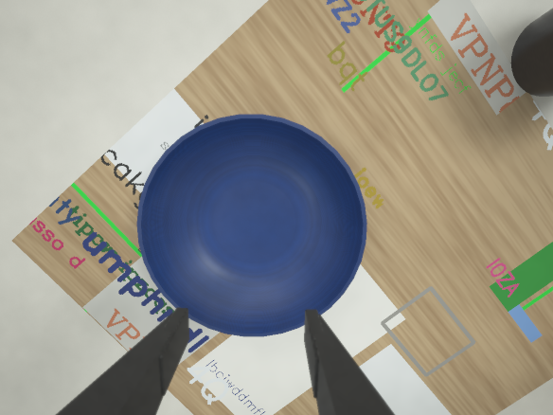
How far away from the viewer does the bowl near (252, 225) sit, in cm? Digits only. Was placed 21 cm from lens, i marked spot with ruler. 21
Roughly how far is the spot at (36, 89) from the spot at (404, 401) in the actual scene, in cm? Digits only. 37.5
